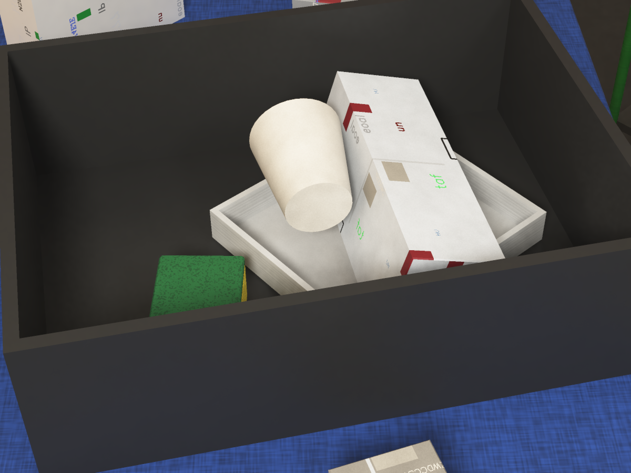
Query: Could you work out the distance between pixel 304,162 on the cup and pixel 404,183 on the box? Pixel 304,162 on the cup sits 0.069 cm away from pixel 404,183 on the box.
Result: About 0.069 m, going by the photo. Is 0.069 cm a typo?
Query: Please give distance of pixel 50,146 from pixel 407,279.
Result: 0.362 m
